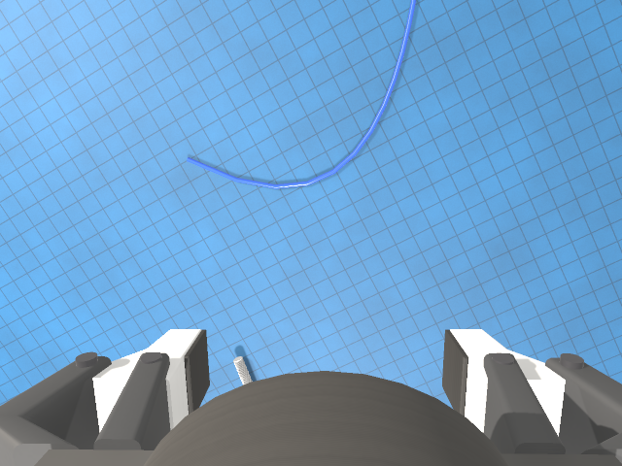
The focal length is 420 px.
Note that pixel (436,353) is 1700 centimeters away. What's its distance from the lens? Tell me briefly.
I think there's been a mix-up: it looks like 32.9 centimeters, not 1700 centimeters.
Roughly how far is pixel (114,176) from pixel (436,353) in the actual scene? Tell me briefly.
My estimate is 28.3 centimeters.
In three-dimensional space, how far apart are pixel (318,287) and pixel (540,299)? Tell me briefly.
Roughly 16.8 centimeters.
